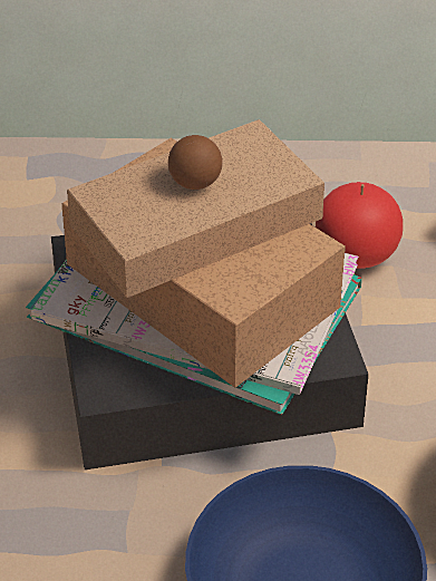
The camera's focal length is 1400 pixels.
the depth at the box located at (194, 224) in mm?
The box located at (194, 224) is at a depth of 997 mm.

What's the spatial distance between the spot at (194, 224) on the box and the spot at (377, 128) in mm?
The Euclidean distance from the spot at (194, 224) on the box to the spot at (377, 128) measures 641 mm.

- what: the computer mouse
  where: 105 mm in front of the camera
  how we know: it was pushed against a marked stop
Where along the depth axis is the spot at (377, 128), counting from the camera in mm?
The camera is separated from the spot at (377, 128) by 1591 mm.

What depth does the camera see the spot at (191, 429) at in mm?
The camera depth at the spot at (191, 429) is 1066 mm.

